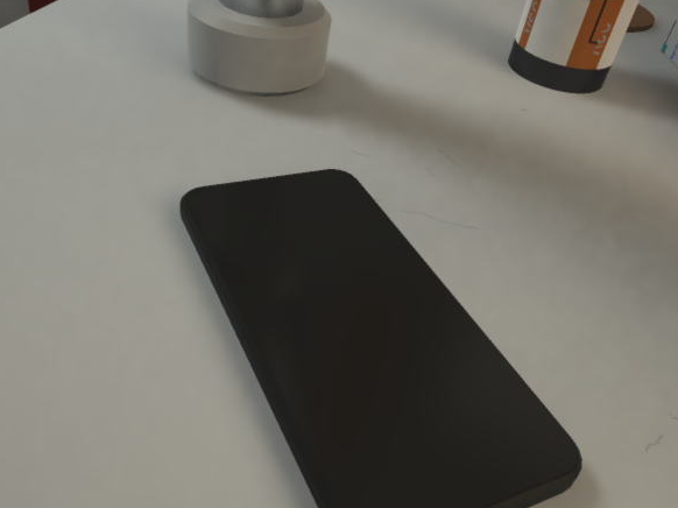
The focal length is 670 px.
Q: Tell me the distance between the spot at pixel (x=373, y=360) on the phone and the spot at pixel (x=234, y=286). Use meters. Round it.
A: About 0.05 m, straight-line.
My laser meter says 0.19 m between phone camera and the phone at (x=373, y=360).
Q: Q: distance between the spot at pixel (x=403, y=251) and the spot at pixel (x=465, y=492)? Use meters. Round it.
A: Straight line: 0.09 m.
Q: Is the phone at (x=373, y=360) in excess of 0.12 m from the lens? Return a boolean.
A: true
